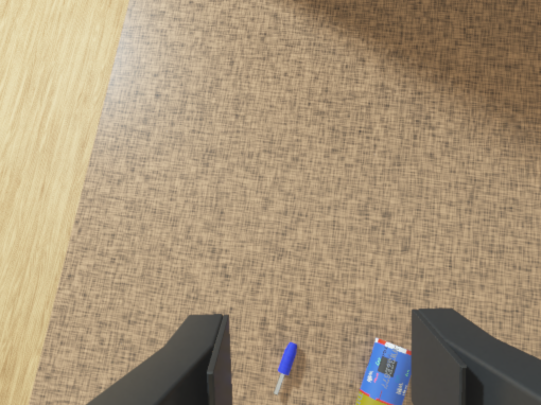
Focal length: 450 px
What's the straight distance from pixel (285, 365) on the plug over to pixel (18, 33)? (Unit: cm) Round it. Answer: 146
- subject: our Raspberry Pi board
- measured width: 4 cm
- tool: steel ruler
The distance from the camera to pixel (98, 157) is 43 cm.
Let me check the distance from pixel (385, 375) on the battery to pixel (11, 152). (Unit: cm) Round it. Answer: 130
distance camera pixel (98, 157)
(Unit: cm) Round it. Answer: 43
